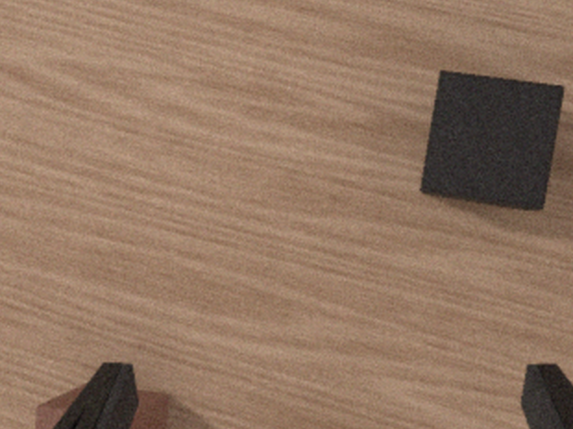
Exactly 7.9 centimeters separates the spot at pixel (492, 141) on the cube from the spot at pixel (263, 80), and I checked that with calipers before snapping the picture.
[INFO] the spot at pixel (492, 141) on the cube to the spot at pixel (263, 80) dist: 7.9 centimeters.
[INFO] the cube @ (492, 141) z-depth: 17.1 centimeters.
